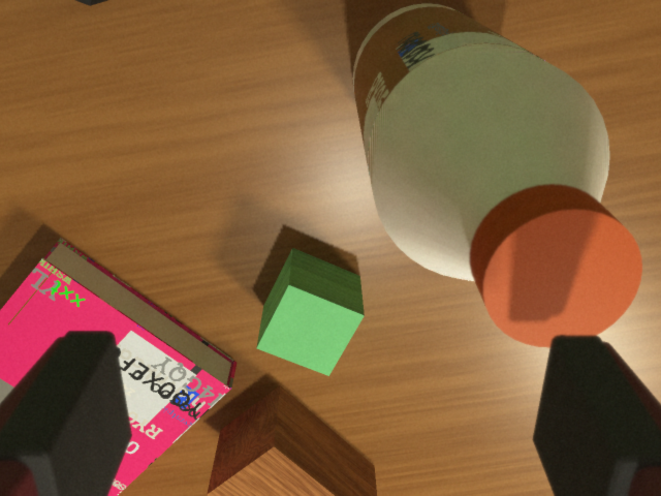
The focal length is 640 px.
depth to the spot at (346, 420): 385 millimetres
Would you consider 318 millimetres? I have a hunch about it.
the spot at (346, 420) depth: 385 millimetres
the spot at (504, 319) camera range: 125 millimetres
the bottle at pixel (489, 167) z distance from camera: 139 millimetres
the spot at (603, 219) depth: 115 millimetres
